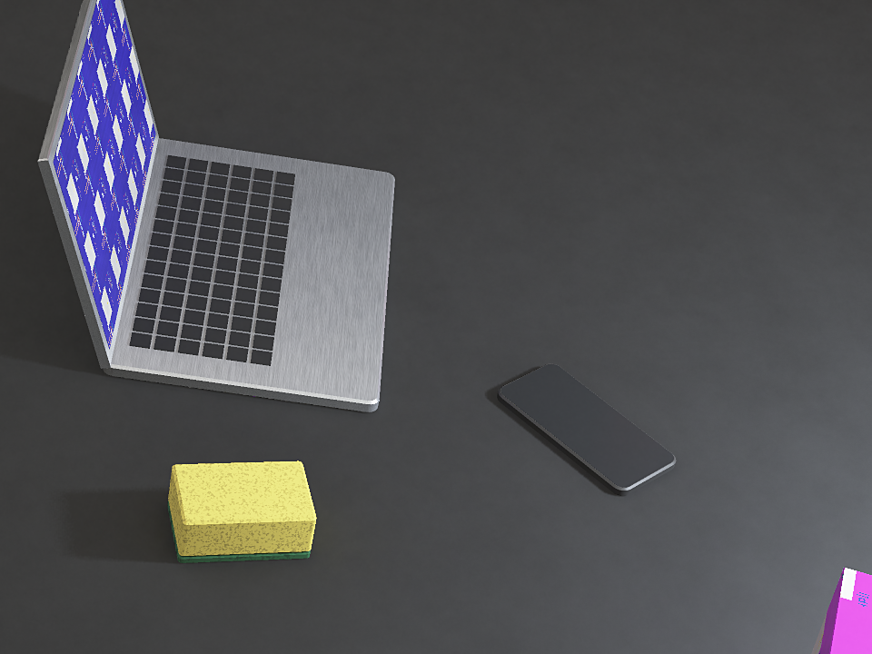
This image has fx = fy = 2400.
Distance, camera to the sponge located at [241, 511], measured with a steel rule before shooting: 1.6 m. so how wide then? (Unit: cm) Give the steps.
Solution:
Distance from the camera ~ 160.0 cm (given)
Endpoints: (240, 462), (243, 559)
Span in pixels = sqrt((243 - 240)**2 + (559 - 462)**2) = 97 px
Actual span = distance from the camera * span in pixels / focal length = 160.0 * 97 / 2400 = 6.5 cm
